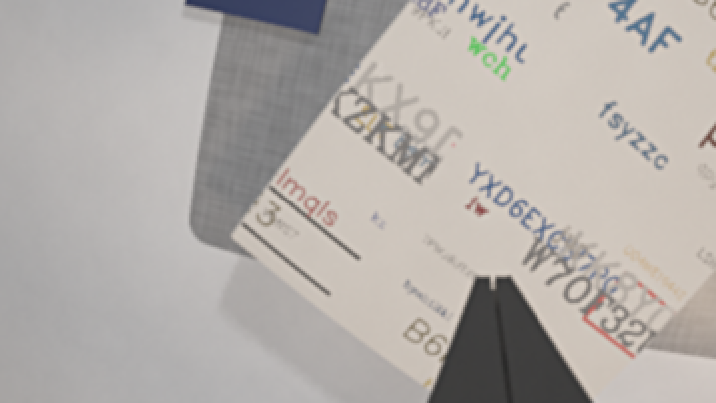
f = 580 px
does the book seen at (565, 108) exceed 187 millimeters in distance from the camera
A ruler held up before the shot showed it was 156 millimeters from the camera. Nope
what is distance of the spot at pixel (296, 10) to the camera 187 millimeters
